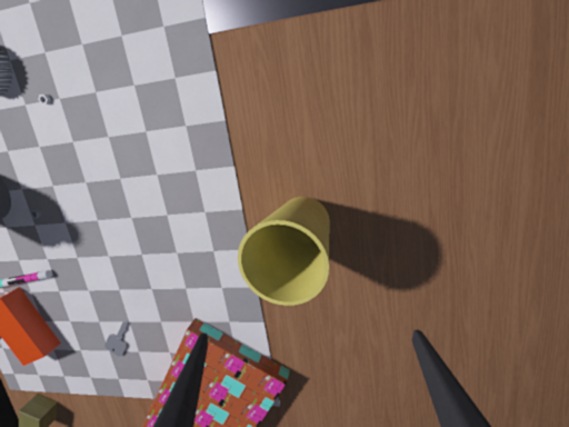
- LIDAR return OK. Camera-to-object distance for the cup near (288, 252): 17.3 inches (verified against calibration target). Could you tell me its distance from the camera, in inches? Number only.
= 17.3
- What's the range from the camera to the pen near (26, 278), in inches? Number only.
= 22.6
